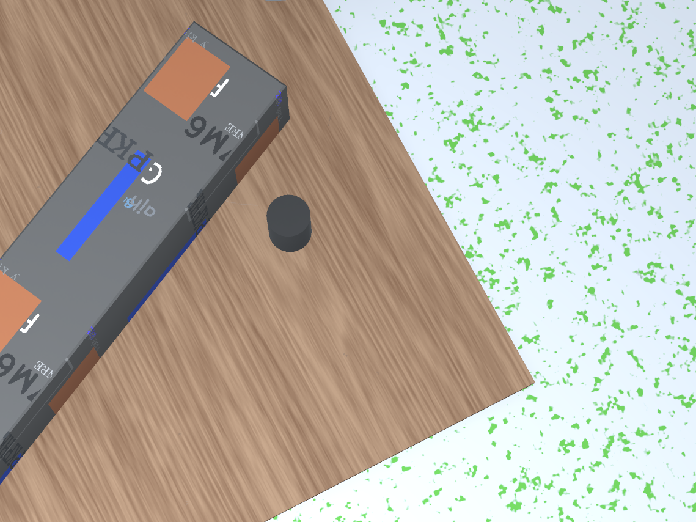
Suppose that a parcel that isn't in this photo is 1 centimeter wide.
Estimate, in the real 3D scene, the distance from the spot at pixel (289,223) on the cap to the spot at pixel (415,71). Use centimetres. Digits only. 8.9
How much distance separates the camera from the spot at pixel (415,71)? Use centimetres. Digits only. 82.5
